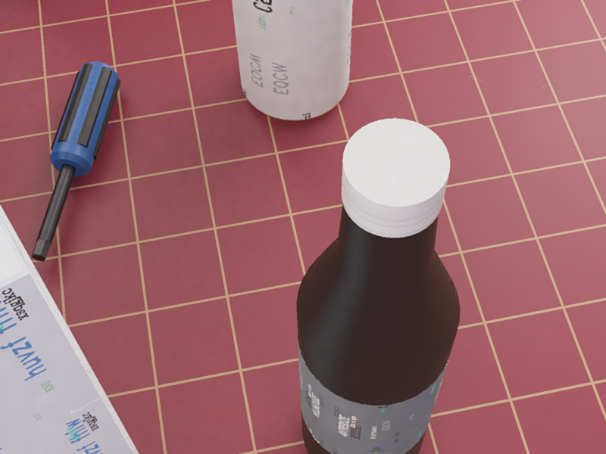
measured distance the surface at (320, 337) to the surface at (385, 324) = 3cm
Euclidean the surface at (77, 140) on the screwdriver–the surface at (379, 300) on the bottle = 28cm
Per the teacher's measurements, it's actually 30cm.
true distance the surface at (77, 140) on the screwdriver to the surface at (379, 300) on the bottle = 30cm
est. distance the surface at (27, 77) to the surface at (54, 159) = 9cm
